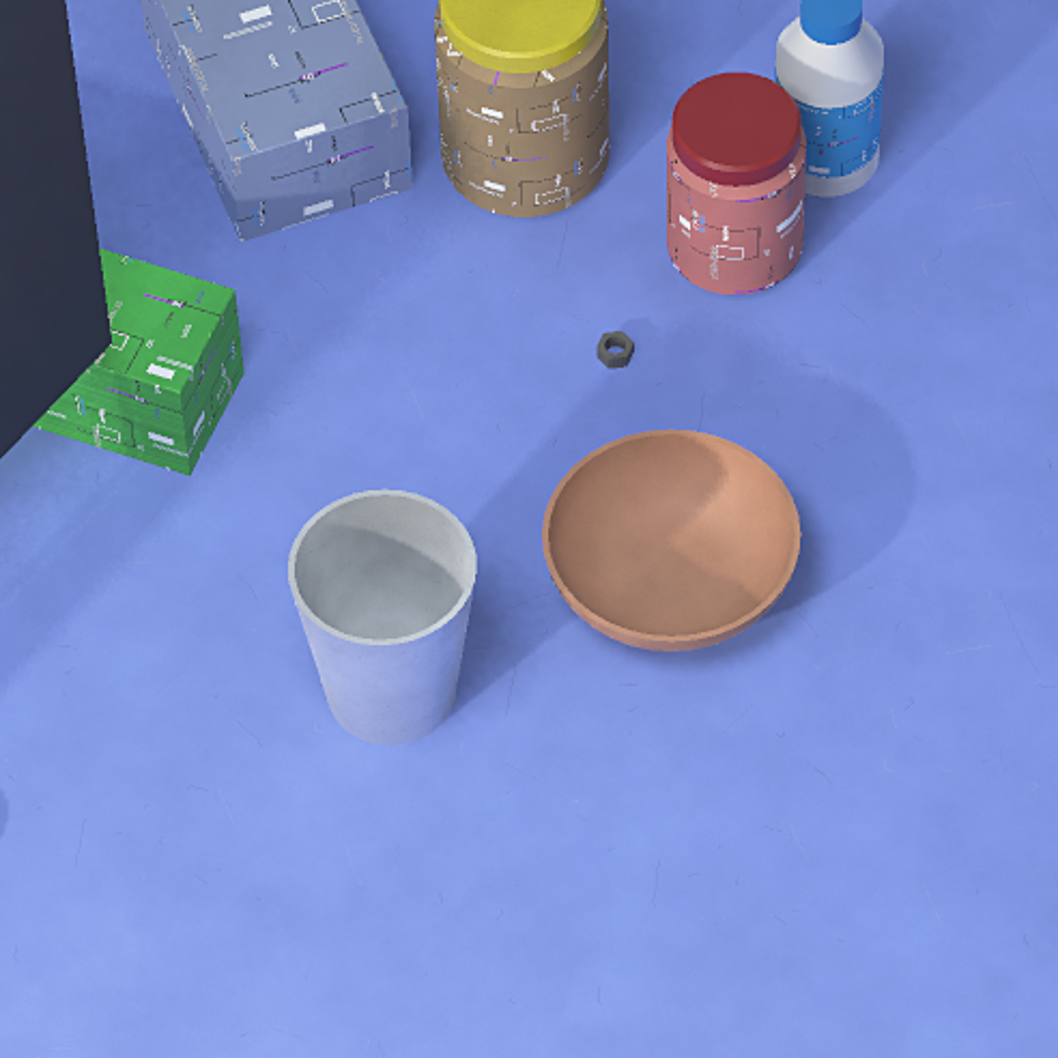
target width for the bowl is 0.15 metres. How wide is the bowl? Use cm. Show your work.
Depth ≈ 263.0 cm
Opposite edges: (542, 540), (798, 540)
Size in the image = 798 - 542 = 256 px
Focal length ≈ 5580 px
Physical size = depth · size in the image / focal length = 263.0 · 256 / 5580 = 12.1 cm
